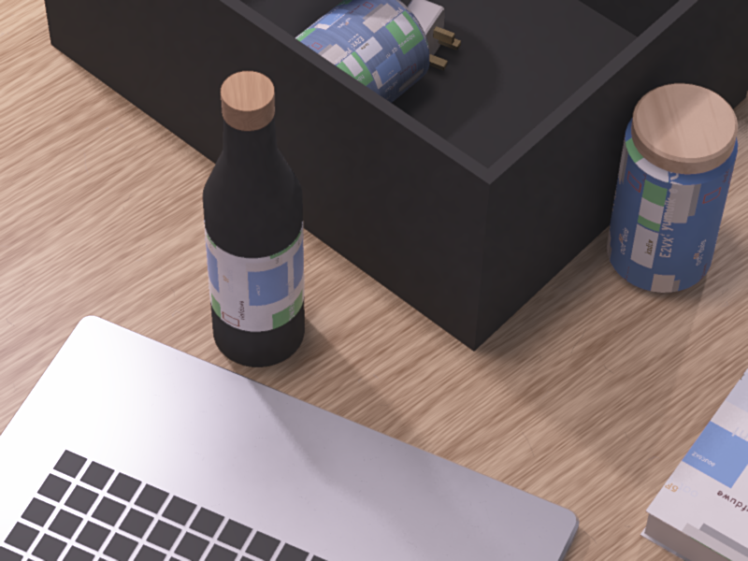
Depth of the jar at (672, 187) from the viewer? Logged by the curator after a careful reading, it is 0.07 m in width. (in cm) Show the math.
True size = 7.0 cm (from the question)
Edge pixels: (618, 177), (725, 198)
Size in pixels = sqrt((725 - 618)^2 + (198 - 177)^2) = 109 px
Focal length ≈ 2120 px
Distance from the camera = focal length * true size / size in pixels = 2120 * 7.0 / 109 = 136.1 cm
